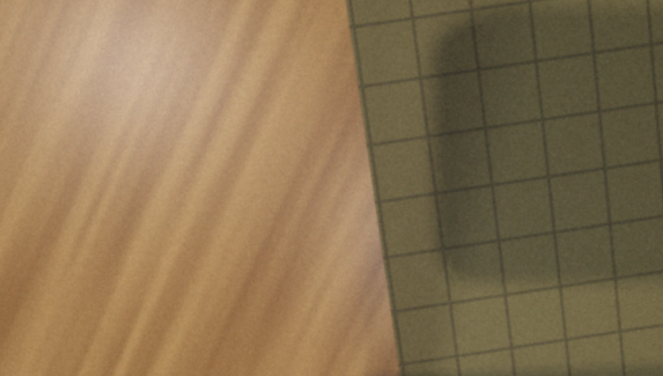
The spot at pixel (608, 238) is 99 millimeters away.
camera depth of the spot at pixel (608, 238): 99 millimeters.
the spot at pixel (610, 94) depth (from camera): 97 millimeters.
